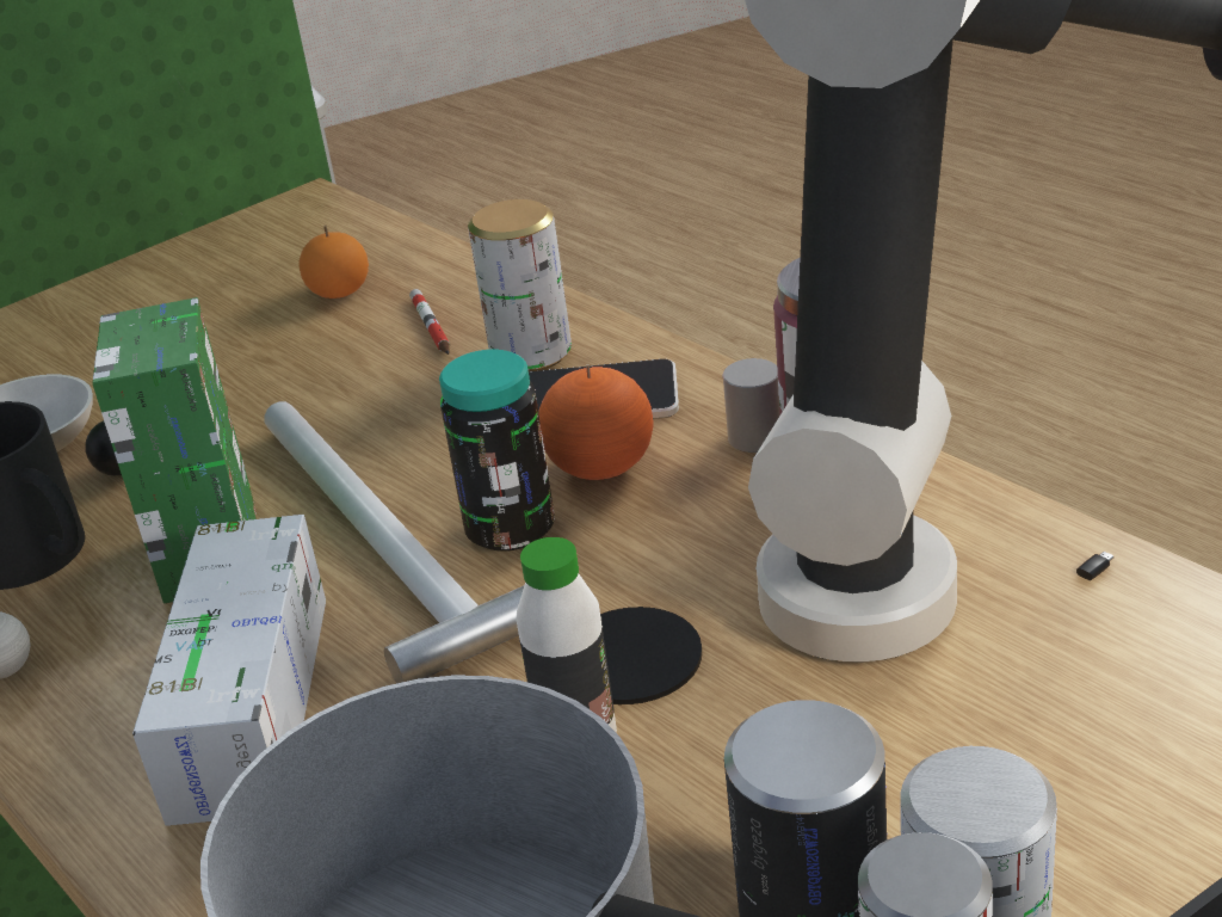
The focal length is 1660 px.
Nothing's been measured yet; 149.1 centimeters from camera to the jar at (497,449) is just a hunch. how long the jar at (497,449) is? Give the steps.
Depth ≈ 108.7 cm
Edges: (480, 350), (511, 549)
Size in the image = √((511 − 480)² + (549 − 350)²) = 201 px
Real size = depth × size in the image ÷ focal length = 108.7 × 201 ÷ 1660 = 13.2 cm
